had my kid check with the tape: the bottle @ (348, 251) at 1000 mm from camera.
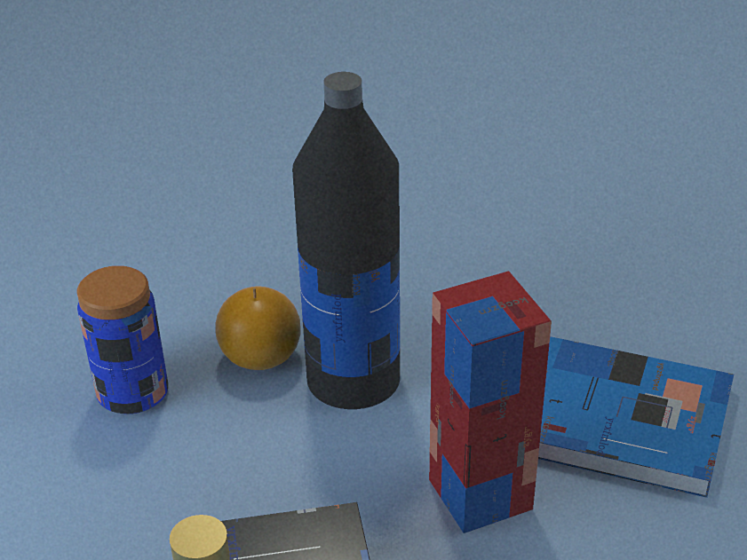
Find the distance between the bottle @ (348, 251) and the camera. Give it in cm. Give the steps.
Distance from the camera: about 100.0 cm, as given
So the depth is 100.0 cm.
